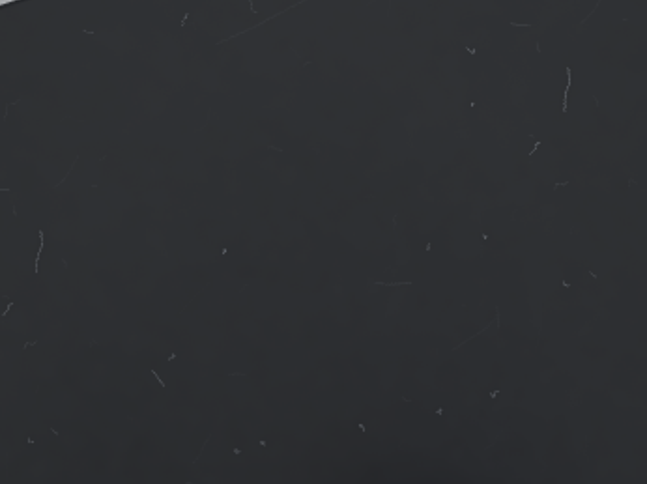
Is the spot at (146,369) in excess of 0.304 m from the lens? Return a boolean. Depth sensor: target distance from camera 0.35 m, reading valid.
true
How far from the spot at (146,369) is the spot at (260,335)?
~0.037 m
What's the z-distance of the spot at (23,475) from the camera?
~0.351 m
